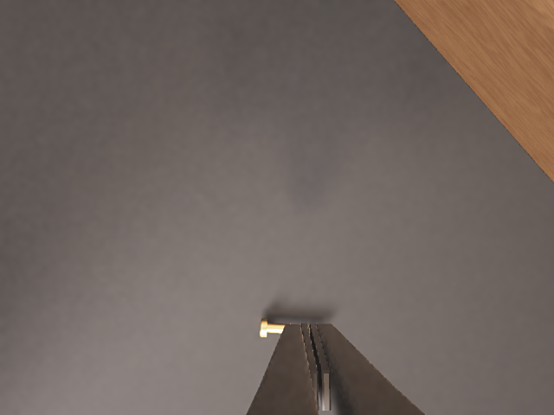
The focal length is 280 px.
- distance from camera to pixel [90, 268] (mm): 190
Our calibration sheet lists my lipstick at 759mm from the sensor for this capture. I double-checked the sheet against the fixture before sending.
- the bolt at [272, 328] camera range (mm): 181
